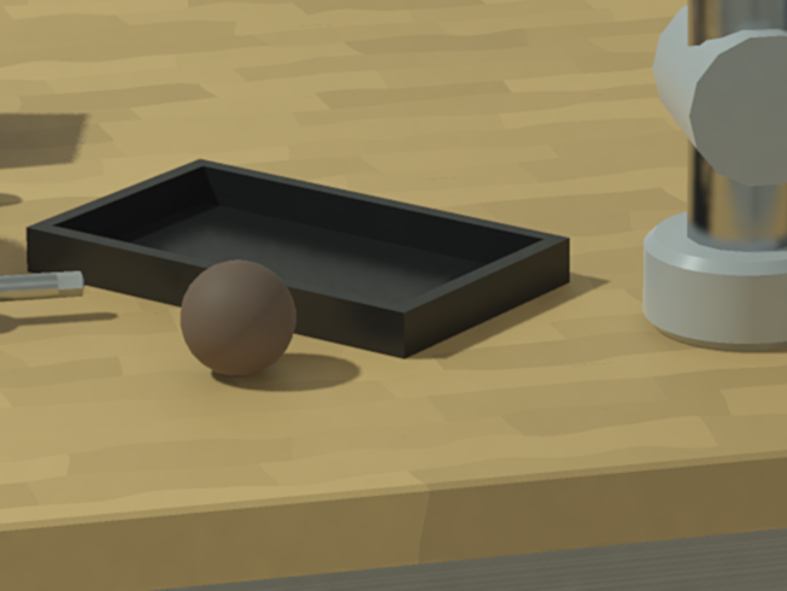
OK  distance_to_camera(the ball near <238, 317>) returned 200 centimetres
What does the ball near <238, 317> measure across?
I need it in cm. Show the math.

Distance from the camera ≈ 200.0 cm (as stated)
Opposite edges: (197, 359), (278, 278)
Size in the image = √((278 − 197)² + (359 − 278)²) = 115 px
Focal length ≈ 5530 px
Real size = distance from the camera × size in the image ÷ focal length = 200.0 × 115 ÷ 5530 = 4.2 cm
